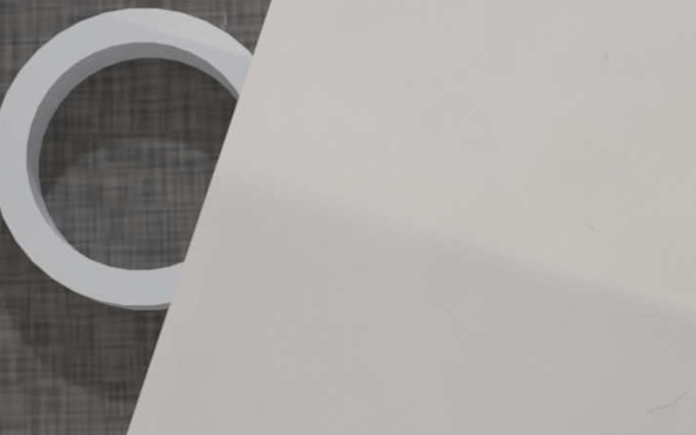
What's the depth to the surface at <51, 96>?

21.4 in

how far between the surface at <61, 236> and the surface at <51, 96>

1.9 in

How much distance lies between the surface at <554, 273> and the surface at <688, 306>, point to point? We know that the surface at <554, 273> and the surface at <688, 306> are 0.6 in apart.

0.6 in

